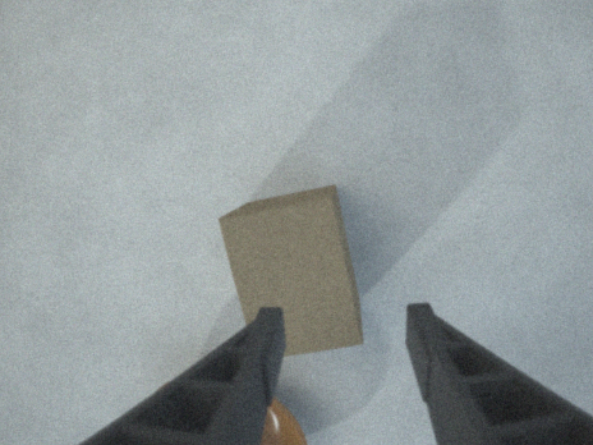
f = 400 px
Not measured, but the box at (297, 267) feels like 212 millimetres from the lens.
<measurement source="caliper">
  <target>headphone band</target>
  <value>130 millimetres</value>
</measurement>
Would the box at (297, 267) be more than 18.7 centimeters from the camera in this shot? No.
